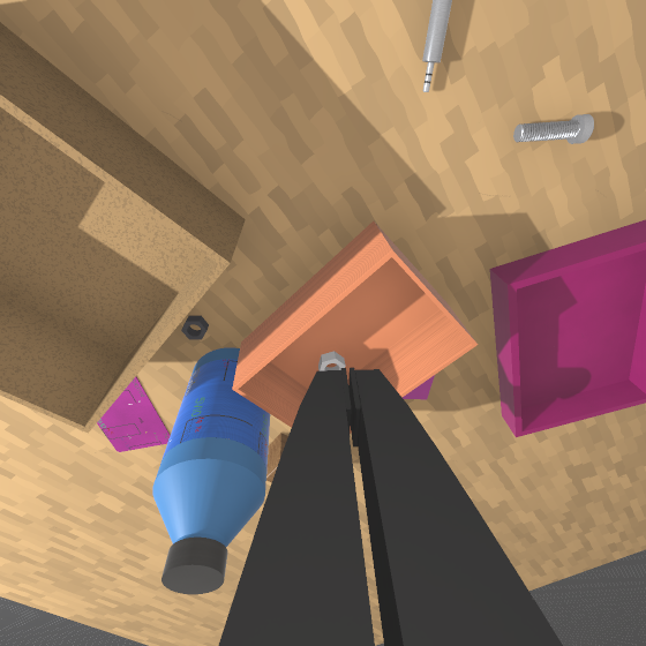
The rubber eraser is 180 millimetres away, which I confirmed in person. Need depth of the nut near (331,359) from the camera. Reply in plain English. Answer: About 293 millimetres from the camera.
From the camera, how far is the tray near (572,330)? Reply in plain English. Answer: 308 millimetres.
